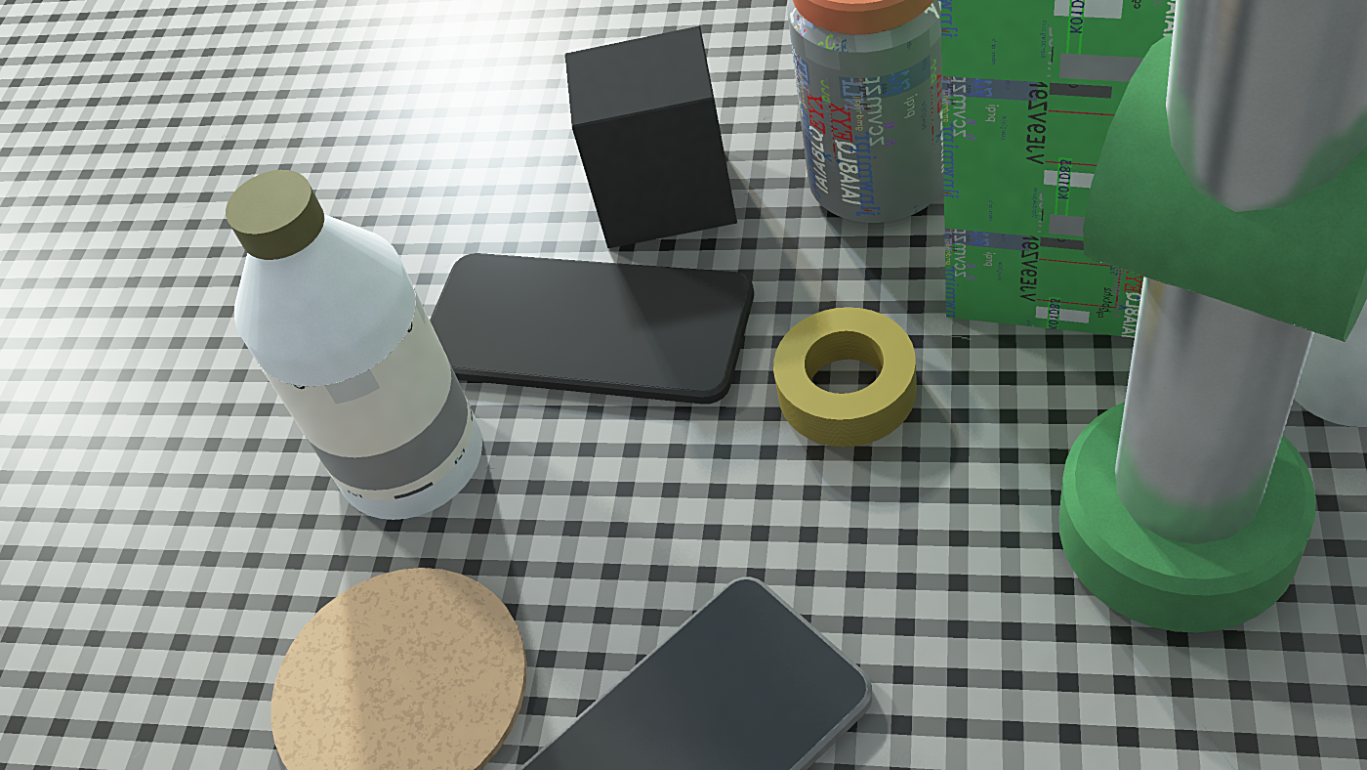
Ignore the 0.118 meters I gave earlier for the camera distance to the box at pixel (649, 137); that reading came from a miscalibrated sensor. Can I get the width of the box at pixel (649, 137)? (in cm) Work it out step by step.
Depth ≈ 60.4 cm
Endpoints: (579, 151), (718, 124)
Size in the image = sqrt((718 - 579)^2 + (151 - 124)^2) = 142 px
Focal length ≈ 1410 px
Actual size = depth * size in the image / focal length = 60.4 * 142 / 1410 = 6.1 cm
